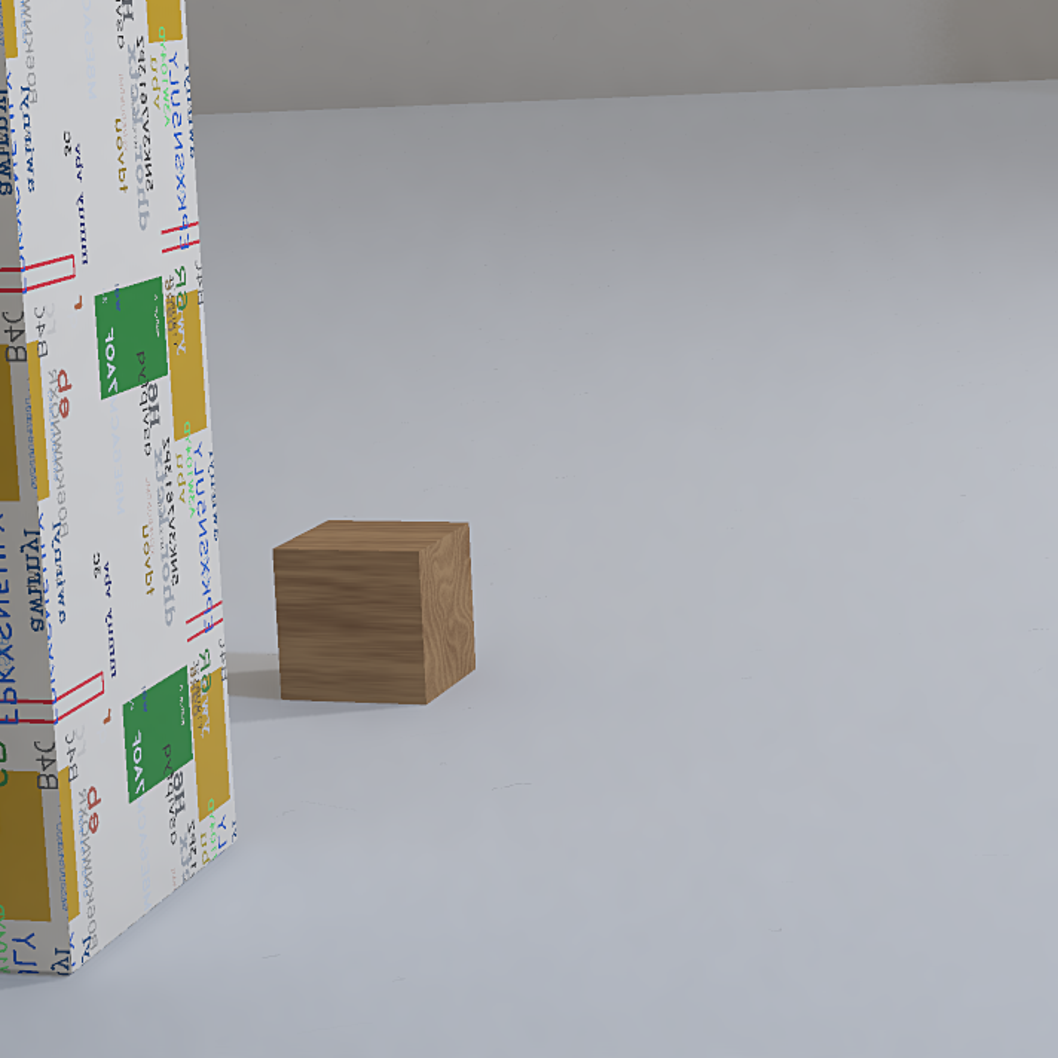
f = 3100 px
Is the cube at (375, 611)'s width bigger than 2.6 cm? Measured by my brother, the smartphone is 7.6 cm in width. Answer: Yes
